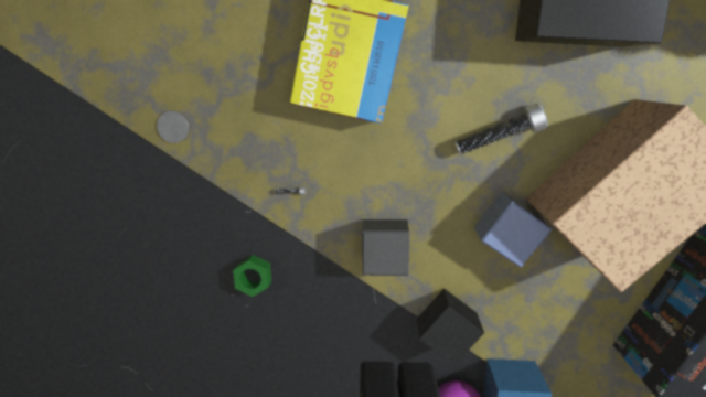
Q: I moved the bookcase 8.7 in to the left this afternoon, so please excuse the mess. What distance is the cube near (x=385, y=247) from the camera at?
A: 14.7 in
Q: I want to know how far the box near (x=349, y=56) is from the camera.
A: 13.8 in
